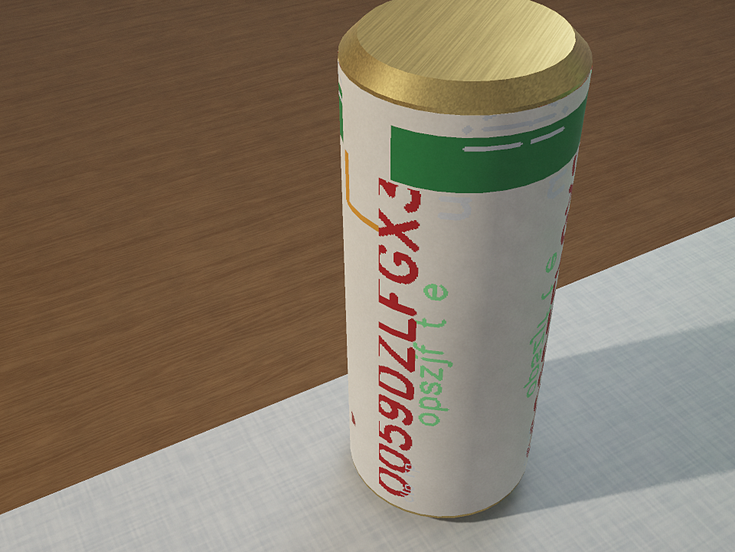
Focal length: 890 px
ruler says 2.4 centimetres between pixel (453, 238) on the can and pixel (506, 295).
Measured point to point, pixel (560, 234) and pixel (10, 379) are 170 centimetres apart.
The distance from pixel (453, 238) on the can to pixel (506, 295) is 2.4 centimetres.
